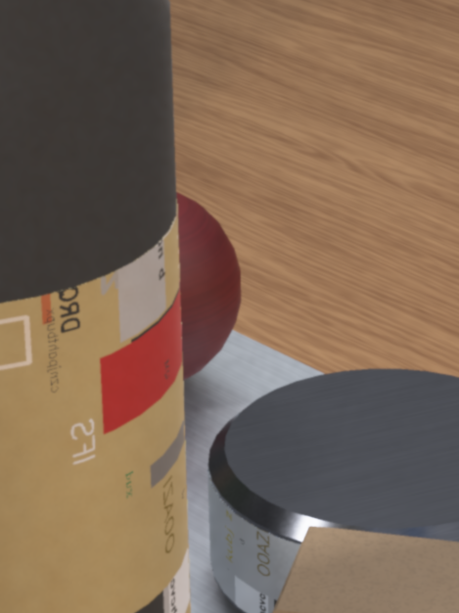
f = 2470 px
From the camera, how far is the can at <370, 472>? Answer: 23 inches.
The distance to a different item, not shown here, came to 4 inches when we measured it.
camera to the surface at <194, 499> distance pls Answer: About 25 inches.
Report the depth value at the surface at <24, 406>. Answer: The camera is 16 inches from the surface at <24, 406>.
